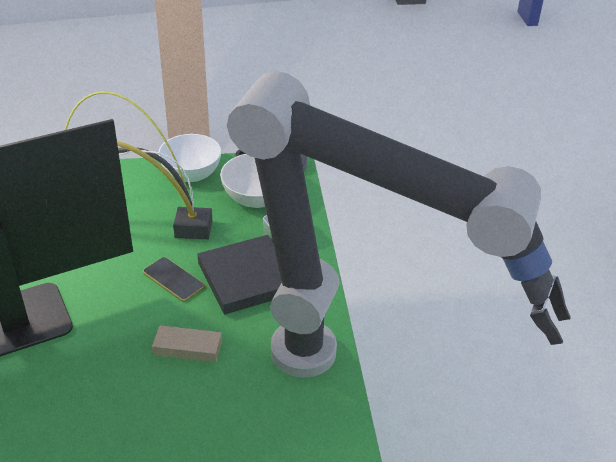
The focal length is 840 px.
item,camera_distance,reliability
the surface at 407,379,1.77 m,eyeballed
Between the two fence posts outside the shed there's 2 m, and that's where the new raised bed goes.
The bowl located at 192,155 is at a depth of 2.27 m.
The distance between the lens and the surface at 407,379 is 2.65 m.
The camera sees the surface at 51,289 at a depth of 1.88 m.
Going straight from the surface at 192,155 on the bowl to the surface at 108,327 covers 0.63 m.
